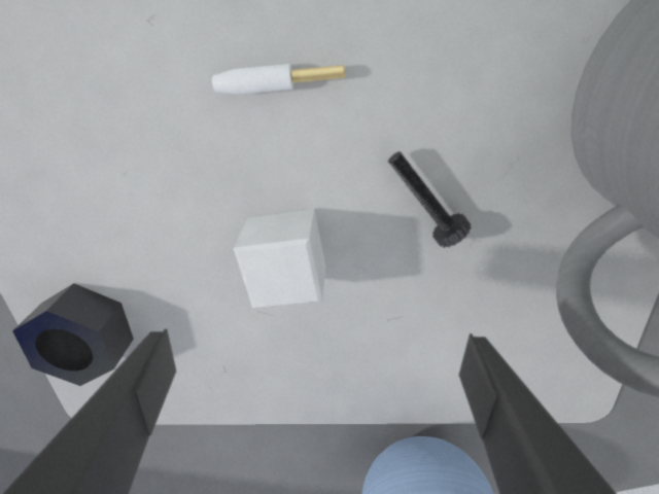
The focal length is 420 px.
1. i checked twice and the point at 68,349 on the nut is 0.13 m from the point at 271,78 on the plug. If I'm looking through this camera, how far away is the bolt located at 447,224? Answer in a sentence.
It's 0.129 m away.
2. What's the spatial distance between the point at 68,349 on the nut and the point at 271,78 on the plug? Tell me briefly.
Based on your figure, 0.13 m.
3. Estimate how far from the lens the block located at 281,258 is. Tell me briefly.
0.12 m.
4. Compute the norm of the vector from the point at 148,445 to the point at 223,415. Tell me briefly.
0.048 m
